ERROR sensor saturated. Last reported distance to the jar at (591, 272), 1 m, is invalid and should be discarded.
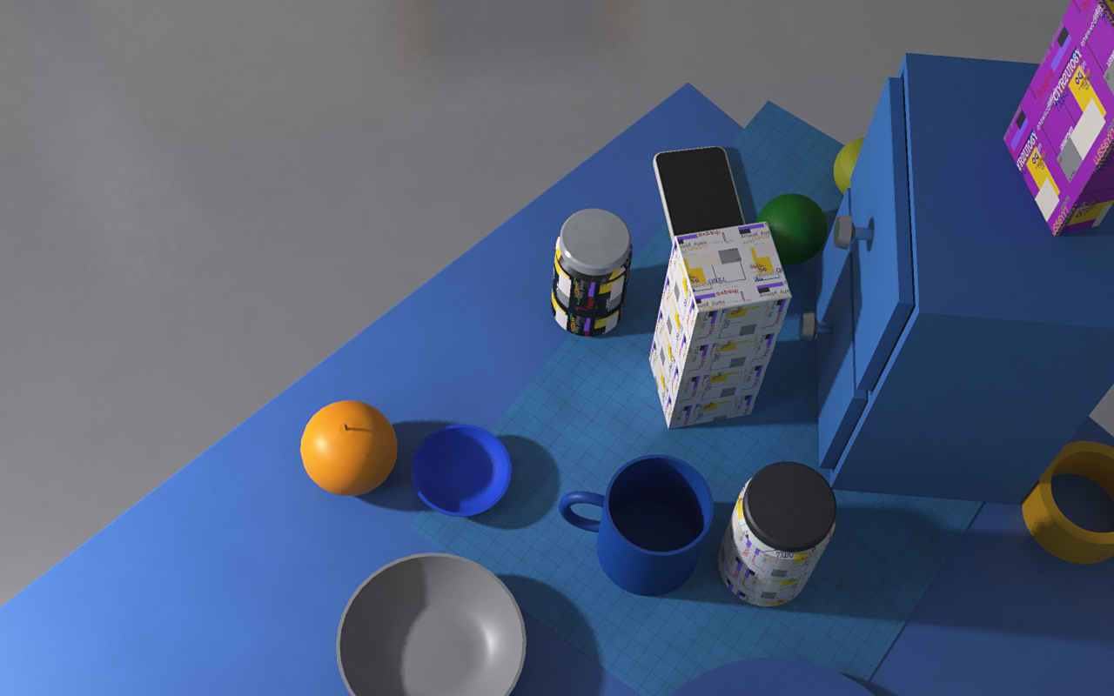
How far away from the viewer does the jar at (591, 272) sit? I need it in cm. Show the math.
Real size ≈ 6.4 cm
Endpoints: (555, 268), (627, 277)
Apparent size = √((627 − 555)² + (277 − 268)²) = 73 px
Focal length ≈ 1550 px
Distance from the camera = focal length × real size / apparent size = 1550 × 6.4 / 73 = 135.9 cm
